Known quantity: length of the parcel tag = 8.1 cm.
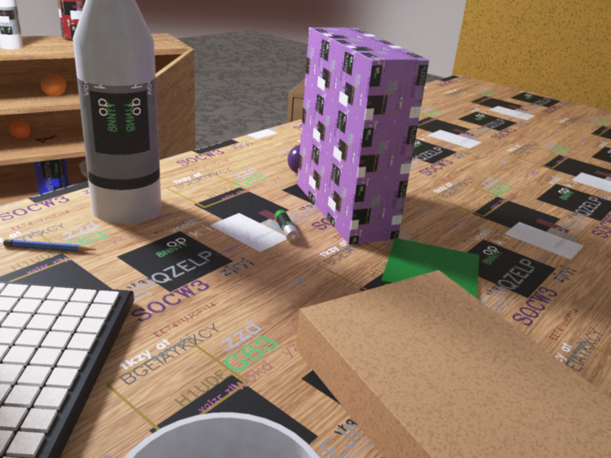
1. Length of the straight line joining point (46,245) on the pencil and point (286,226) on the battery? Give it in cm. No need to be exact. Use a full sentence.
A string stretched from point (46,245) on the pencil to point (286,226) on the battery would measure 24 cm.
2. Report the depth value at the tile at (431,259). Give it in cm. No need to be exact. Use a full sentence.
Along the camera's viewing axis, the tile at (431,259) is 61 cm out.
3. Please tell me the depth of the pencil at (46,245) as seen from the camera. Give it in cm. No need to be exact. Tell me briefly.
The depth of the pencil at (46,245) is 57 cm.
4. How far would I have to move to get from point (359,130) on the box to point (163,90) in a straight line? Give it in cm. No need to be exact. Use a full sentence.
Taking depth into account, point (359,130) on the box and point (163,90) are 116 cm apart.
